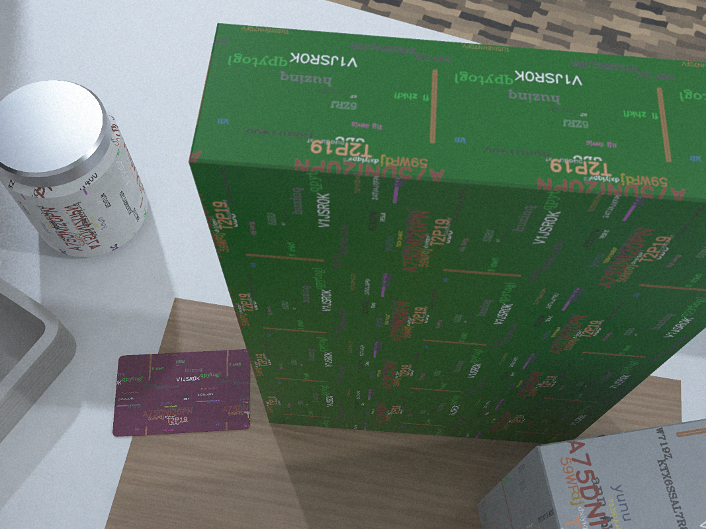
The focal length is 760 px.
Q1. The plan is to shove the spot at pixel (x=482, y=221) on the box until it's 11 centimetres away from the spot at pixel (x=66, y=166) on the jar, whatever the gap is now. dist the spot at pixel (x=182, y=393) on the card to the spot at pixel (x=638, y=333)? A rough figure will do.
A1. 30 centimetres

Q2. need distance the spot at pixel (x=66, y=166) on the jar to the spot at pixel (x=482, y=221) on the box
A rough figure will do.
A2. 30 centimetres

